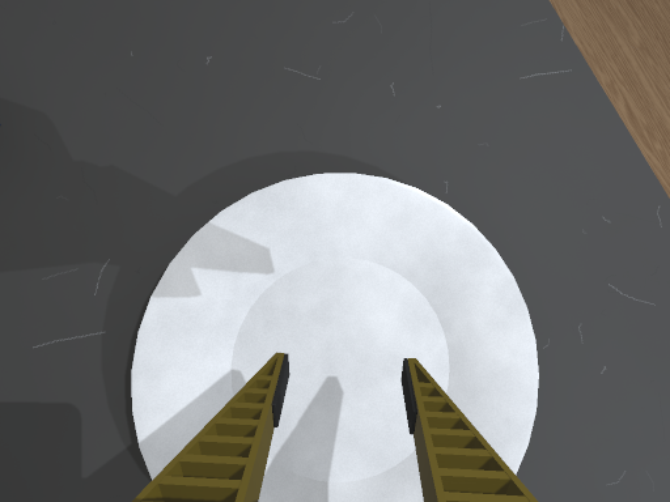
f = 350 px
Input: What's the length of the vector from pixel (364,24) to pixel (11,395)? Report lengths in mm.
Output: 281 millimetres
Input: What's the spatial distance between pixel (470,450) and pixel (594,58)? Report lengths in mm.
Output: 1673 millimetres
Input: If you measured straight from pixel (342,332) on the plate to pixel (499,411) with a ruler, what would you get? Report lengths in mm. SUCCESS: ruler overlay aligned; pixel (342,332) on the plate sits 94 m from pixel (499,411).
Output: Roughly 94 millimetres. The 94 m figure must have the wrong number or unit.
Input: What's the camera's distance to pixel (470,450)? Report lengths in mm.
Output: 106 millimetres
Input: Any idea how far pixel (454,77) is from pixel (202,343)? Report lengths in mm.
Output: 212 millimetres
